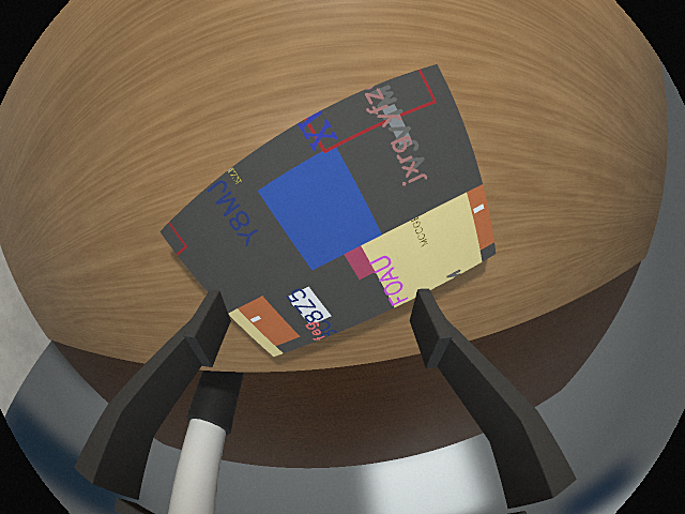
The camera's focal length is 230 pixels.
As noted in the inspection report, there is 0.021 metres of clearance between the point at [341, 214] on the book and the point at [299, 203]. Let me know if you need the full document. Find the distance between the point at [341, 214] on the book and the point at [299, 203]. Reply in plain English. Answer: 0.021 metres, going by the figure you gave.
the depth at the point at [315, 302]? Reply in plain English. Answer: 0.134 metres.
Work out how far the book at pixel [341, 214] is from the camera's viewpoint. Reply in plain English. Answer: Depth: 0.11 metres.
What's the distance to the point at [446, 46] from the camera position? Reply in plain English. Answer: That's 0.077 metres.
